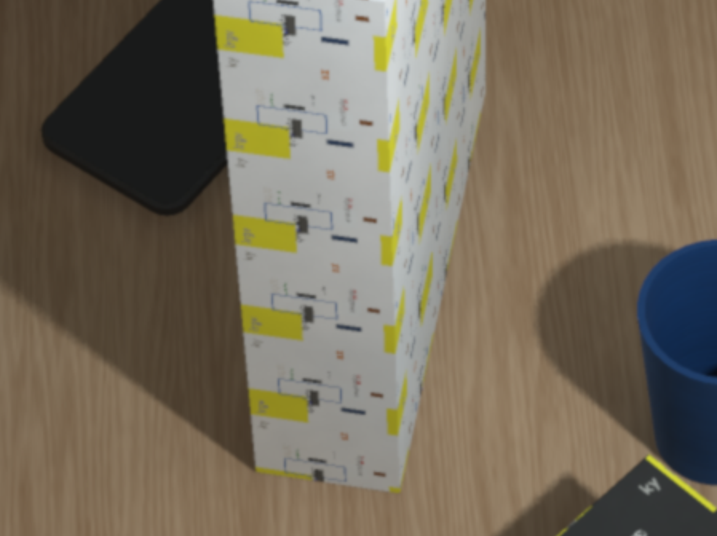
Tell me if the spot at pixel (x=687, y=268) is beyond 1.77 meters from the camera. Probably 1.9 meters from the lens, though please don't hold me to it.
no
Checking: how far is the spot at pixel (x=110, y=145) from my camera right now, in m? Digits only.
1.59
